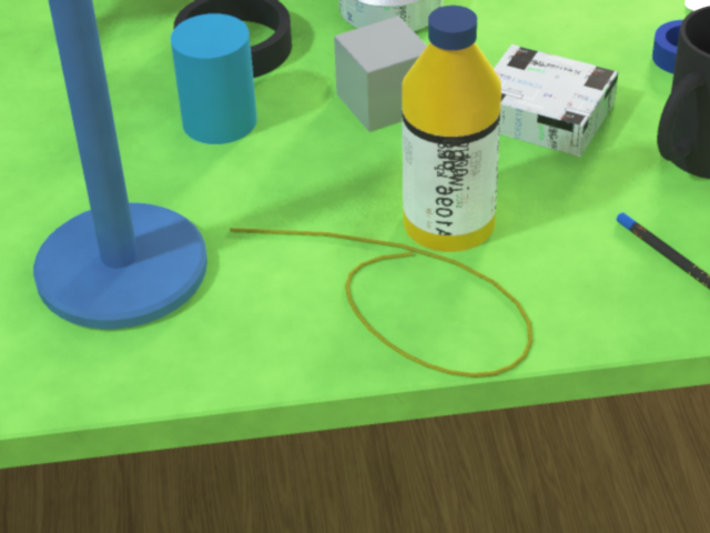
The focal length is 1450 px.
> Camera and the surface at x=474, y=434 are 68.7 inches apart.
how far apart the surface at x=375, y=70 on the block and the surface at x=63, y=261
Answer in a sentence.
It comes to 8.6 inches.
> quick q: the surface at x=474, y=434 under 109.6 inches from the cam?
Yes.
